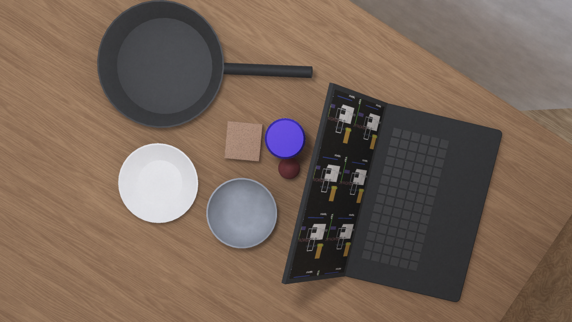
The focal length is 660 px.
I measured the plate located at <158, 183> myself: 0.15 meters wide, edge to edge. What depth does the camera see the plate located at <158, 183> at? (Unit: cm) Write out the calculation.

Real span = 15.0 cm (as stated)
Edge pixels: (129, 154), (186, 211)
Span in the image = √((186 − 129)² + (211 − 154)²) = 81 px
Depth = focal length × real span / span in the image = 660 × 15.0 / 81 = 122.2 cm
